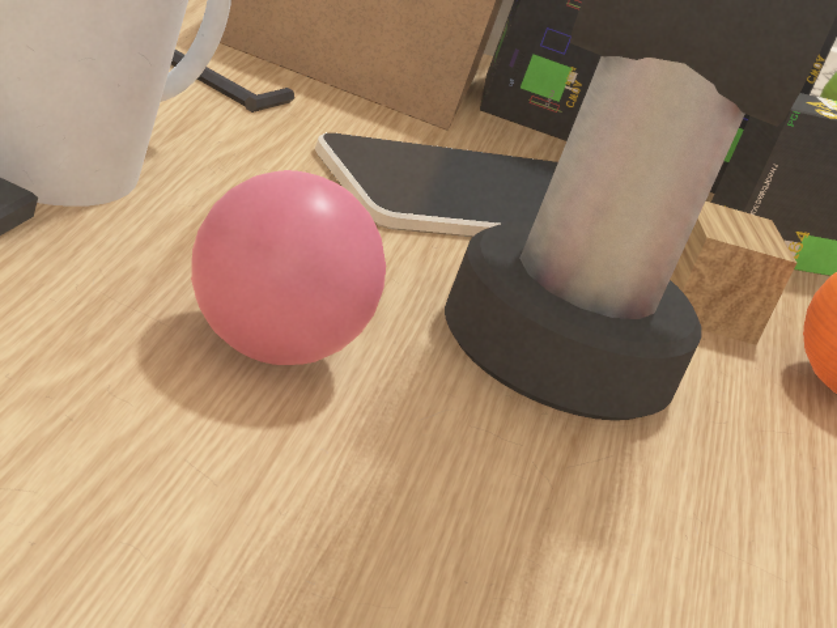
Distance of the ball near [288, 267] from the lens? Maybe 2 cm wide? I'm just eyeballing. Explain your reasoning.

Real size ≈ 6.5 cm
Opposite edges: (191, 267), (385, 267)
Apparent size = 385 - 191 = 194 px
Focal length ≈ 1650 px
Distance from the camera = focal length · real size / apparent size = 1650 · 6.5 / 194 = 55.3 cm
